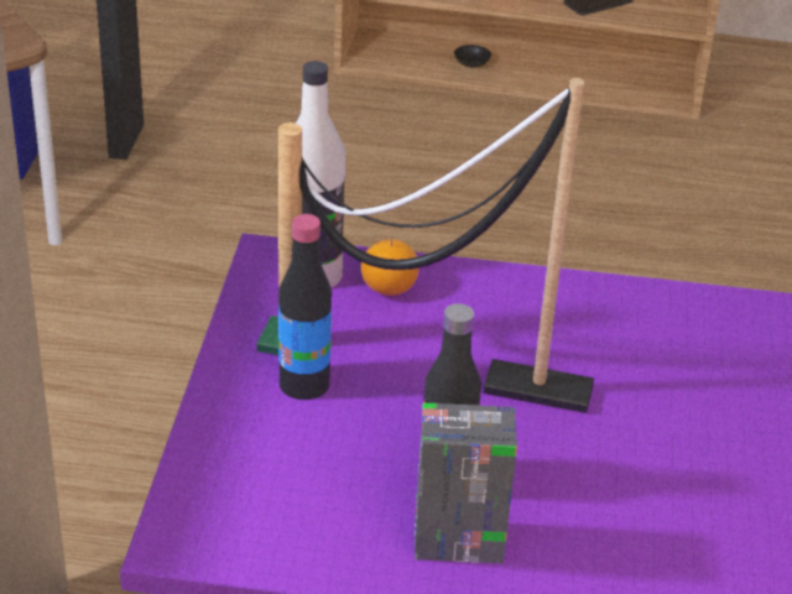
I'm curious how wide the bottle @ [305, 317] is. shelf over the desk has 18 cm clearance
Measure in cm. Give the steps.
Depth ≈ 179.9 cm
Edge pixels: (279, 306), (331, 306)
Size in the image = 331 − 279 = 52 px
Focal length ≈ 1610 px
Physical size = depth × size in the image / focal length = 179.9 × 52 / 1610 = 5.8 cm
